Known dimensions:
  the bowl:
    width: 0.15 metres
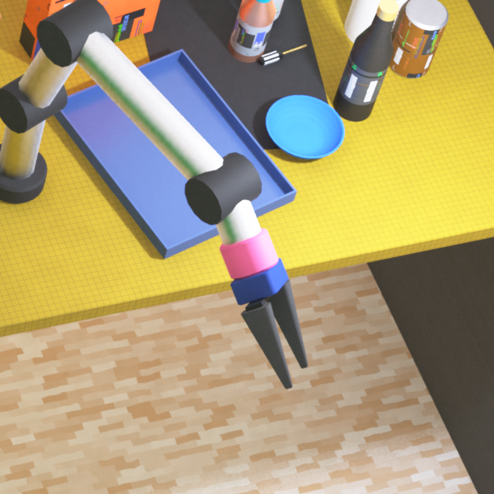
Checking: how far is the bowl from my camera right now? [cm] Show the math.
True span ≈ 15.0 cm (given)
Edges: (266, 127), (343, 127)
Apparent span = 343 - 266 = 77 px
Focal length ≈ 2810 px
Distance = focal length * true span / apparent span = 2810 * 15.0 / 77 = 547.4 cm
